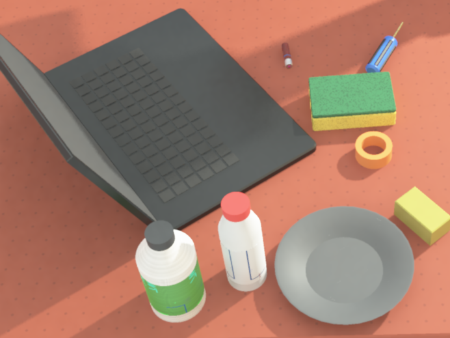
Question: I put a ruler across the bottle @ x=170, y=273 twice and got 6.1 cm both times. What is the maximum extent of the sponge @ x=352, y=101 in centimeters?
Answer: Approximately 10.9 cm

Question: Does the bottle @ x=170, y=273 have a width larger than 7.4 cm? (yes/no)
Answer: No

